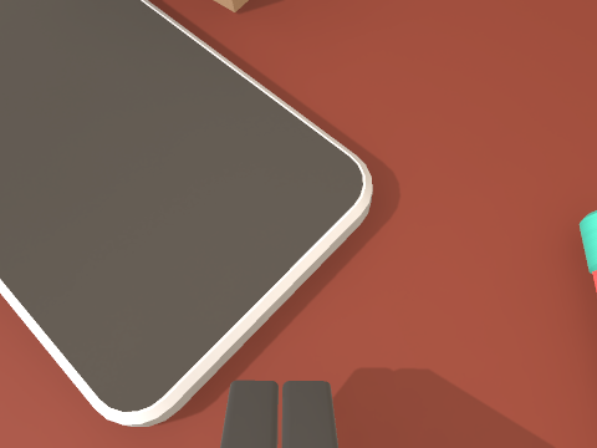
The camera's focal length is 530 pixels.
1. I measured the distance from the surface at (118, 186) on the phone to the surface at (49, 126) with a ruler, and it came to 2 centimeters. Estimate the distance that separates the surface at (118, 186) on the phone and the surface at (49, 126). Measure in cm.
2 centimeters, going by the figure you gave.
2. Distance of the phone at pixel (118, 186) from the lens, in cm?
9.1 centimeters from the camera.
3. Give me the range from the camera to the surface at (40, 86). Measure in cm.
It's 10.2 centimeters away.
